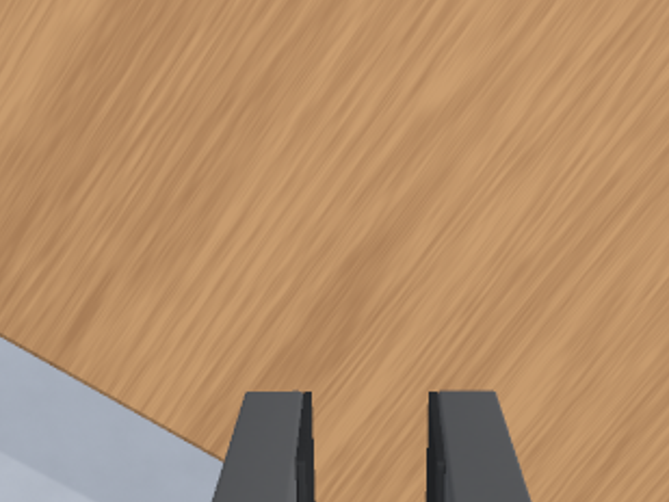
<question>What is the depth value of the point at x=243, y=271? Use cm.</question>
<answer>27.9 centimeters.</answer>
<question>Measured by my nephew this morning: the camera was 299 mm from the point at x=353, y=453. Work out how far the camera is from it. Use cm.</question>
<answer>29.9 centimeters.</answer>
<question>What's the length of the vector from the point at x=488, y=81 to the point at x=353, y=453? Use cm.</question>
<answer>11.6 centimeters.</answer>
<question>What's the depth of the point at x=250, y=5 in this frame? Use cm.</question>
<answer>26 centimeters.</answer>
